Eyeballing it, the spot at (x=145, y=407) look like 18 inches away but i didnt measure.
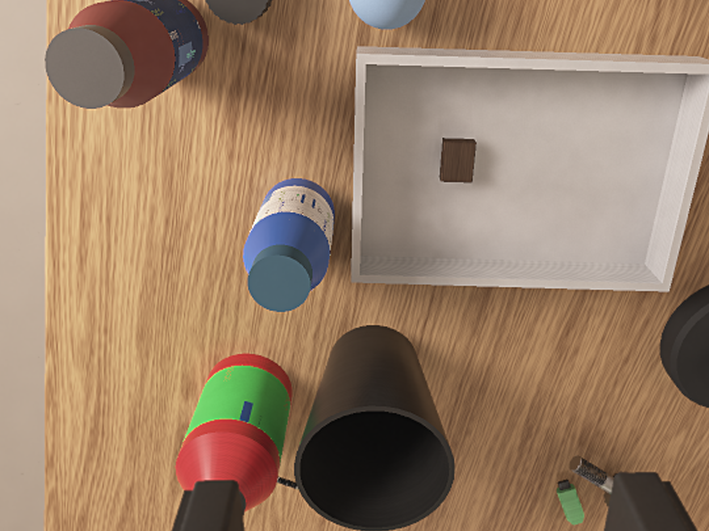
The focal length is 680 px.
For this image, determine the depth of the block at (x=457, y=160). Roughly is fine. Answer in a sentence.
The depth of the block at (x=457, y=160) is 15 inches.

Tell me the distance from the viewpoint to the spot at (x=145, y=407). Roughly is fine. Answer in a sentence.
The camera sees the spot at (x=145, y=407) at a depth of 19 inches.

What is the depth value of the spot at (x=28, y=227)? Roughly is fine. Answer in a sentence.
The depth of the spot at (x=28, y=227) is 50 inches.

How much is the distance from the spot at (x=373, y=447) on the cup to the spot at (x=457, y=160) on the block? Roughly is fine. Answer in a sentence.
In the real scene, the spot at (x=373, y=447) on the cup and the spot at (x=457, y=160) on the block are separated by 7 inches, point to point.

